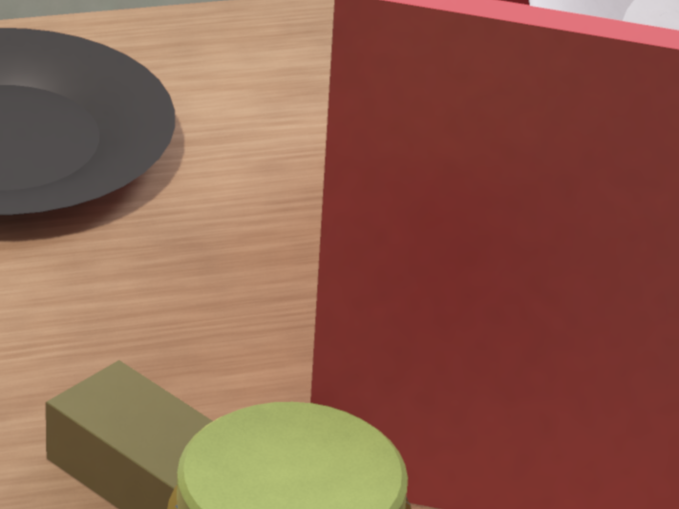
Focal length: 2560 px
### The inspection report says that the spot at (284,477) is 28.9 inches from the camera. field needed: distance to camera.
28.9 inches

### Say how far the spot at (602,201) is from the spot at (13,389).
approx. 9.7 inches

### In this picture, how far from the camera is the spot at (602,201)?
approx. 31.6 inches

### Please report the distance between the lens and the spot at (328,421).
approx. 29.7 inches

